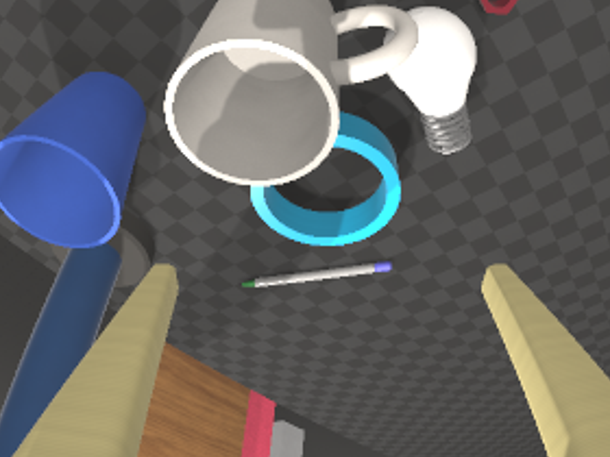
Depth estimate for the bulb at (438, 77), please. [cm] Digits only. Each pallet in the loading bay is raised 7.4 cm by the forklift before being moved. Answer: 20
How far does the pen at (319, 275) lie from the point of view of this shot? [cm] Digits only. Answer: 37.5
